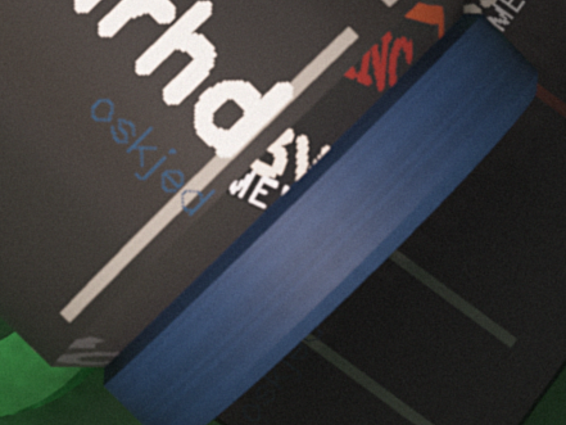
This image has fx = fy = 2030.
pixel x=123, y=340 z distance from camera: 269 mm
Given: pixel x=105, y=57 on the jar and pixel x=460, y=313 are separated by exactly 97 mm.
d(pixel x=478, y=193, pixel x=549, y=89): 20 mm
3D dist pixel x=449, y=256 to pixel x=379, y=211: 75 mm
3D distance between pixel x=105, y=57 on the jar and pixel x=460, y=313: 97 mm
